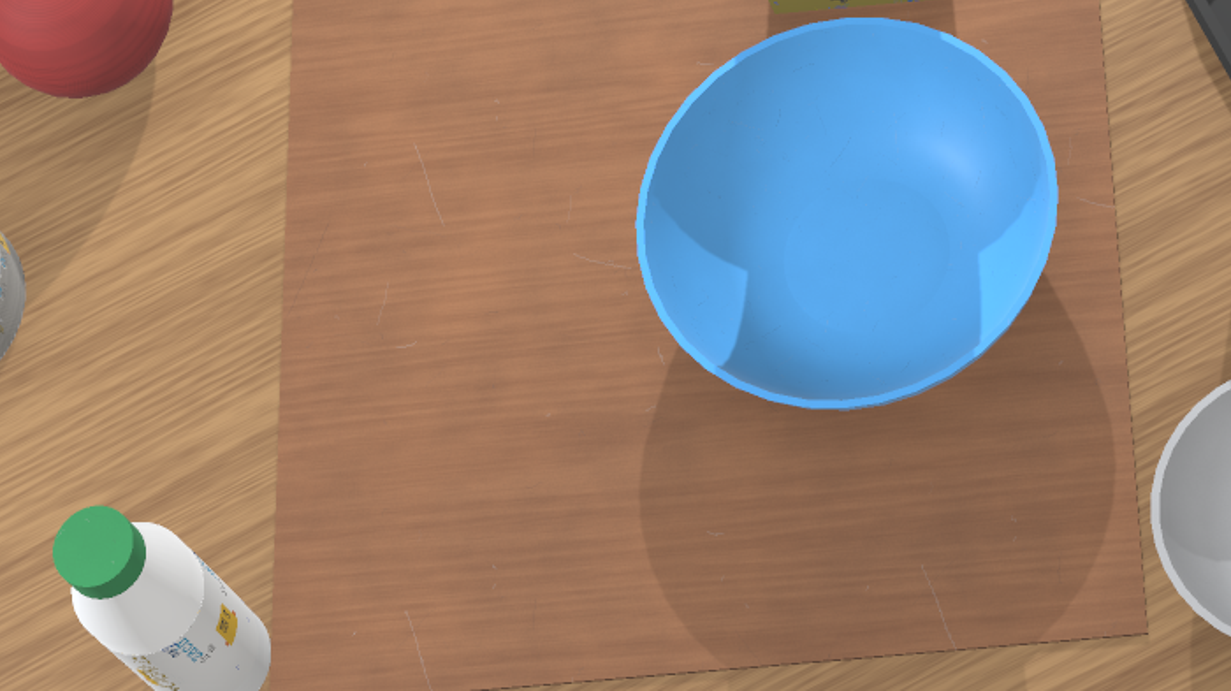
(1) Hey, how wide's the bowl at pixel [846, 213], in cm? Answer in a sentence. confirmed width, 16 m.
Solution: Roughly 16 cm. The 16 m figure must have the wrong number or unit.
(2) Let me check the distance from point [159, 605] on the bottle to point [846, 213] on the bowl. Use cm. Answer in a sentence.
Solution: I'd say 30 cm.
